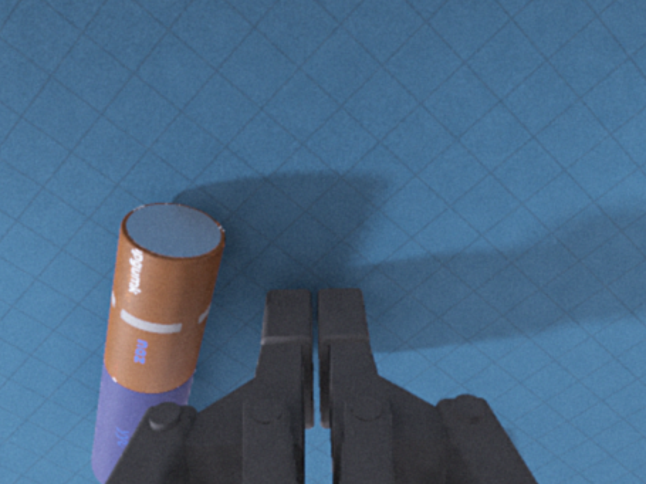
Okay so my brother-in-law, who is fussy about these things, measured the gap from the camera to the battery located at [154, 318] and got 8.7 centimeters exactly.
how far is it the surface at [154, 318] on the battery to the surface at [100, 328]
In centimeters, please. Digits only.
2.7
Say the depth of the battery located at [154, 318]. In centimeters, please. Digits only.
8.7
